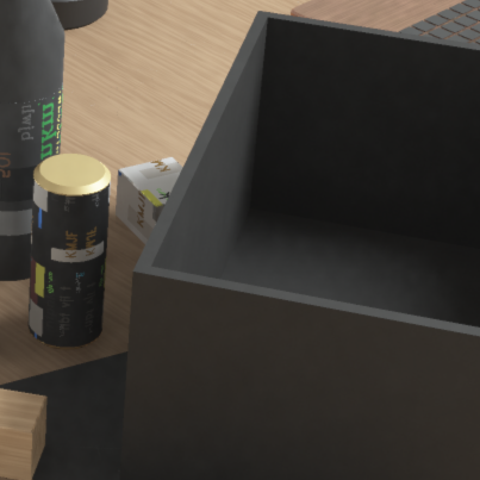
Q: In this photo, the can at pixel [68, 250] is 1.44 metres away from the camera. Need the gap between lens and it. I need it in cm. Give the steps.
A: Distance = 144.0 cm (your figure)
So the depth is 144.0 cm.
